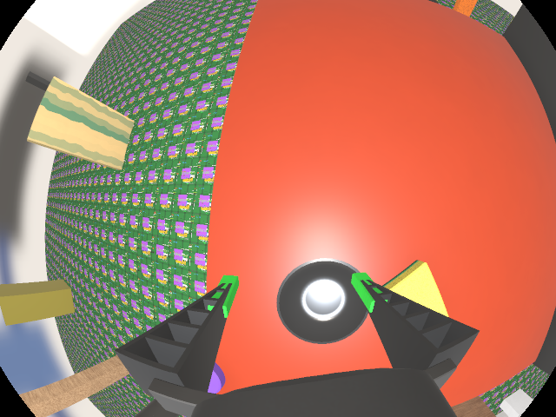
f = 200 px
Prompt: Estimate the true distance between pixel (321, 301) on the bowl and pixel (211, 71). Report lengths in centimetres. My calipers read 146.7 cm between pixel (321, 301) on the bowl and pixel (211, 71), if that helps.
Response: 146.7

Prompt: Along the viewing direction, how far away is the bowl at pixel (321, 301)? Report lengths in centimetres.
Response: 22.1

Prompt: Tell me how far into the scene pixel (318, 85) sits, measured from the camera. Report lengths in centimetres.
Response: 25.4

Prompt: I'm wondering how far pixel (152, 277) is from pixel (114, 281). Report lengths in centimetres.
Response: 53.2

